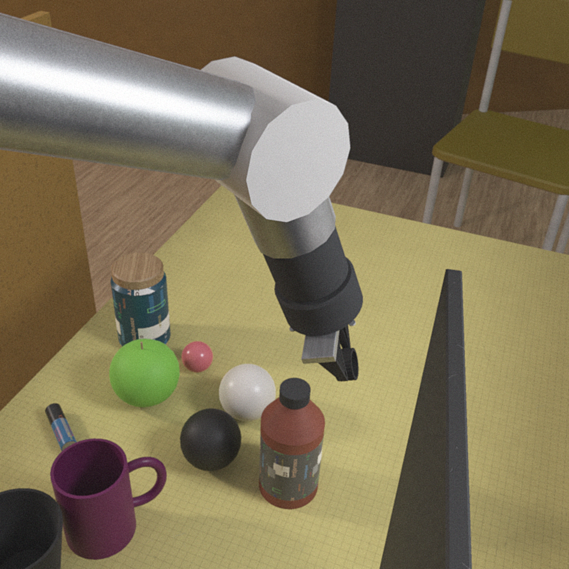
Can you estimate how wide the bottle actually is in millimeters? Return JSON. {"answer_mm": 62}
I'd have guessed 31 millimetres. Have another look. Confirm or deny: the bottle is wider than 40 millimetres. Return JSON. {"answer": true}
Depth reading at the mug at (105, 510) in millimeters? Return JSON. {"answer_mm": 623}
